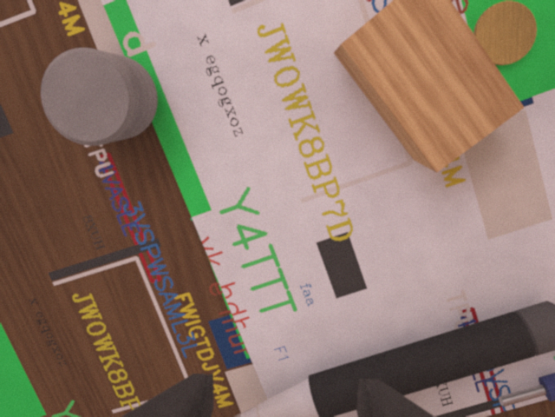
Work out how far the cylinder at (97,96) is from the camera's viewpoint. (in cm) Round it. about 15 centimetres
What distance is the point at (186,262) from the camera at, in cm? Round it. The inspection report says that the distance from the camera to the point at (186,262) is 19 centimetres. 19 centimetres
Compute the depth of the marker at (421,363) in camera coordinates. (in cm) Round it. about 18 centimetres
